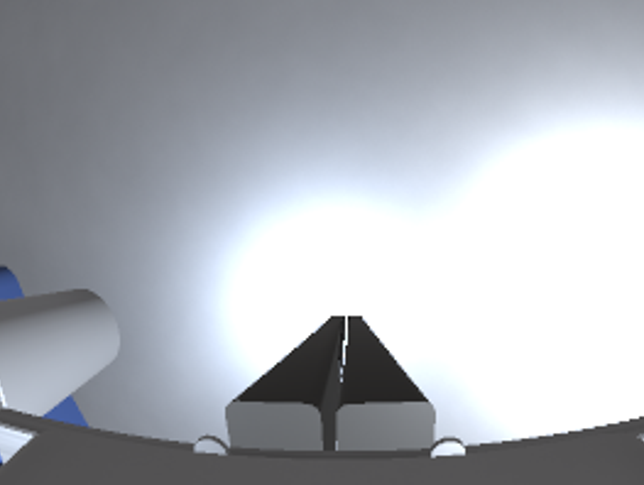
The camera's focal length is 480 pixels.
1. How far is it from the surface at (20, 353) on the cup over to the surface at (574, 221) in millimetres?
281
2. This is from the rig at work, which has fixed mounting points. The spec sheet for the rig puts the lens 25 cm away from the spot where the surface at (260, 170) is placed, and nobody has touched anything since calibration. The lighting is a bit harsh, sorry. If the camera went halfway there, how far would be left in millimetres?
125
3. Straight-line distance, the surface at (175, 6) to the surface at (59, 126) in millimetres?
116
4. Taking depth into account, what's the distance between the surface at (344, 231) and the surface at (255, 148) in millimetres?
64
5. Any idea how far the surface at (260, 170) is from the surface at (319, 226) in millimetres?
43
